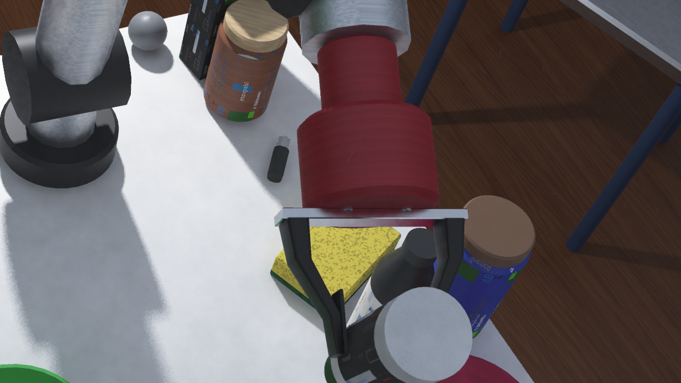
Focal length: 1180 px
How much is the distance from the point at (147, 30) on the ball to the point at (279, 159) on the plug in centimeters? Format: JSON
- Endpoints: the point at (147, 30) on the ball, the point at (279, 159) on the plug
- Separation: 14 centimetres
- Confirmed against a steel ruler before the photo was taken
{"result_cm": 14}
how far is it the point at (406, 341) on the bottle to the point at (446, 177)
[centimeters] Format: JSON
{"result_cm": 114.3}
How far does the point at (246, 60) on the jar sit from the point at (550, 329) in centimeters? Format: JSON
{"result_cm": 75}
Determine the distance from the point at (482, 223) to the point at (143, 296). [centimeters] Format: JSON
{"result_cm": 22.3}
